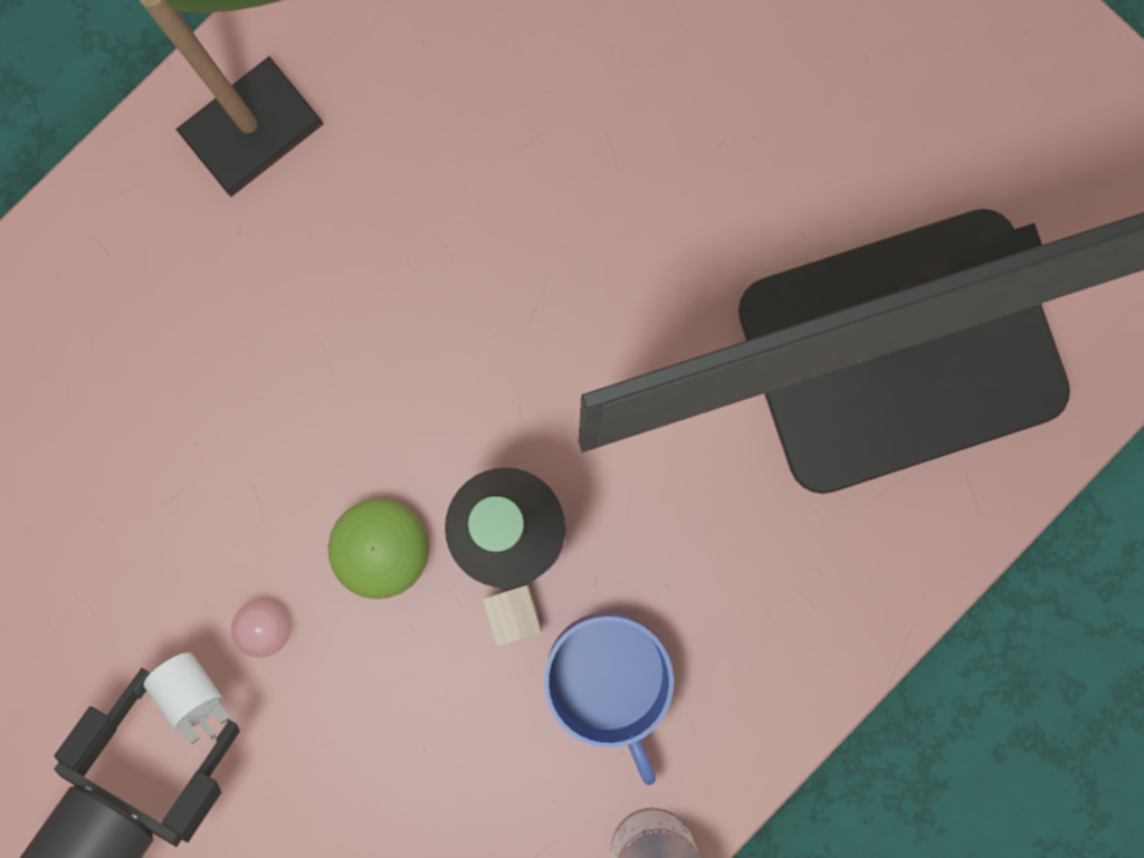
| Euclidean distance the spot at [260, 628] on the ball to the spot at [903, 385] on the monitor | 0.51 m |
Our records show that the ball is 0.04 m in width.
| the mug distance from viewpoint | 1.1 m |
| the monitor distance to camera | 1.11 m |
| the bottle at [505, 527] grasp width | 0.07 m |
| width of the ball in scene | 0.04 m |
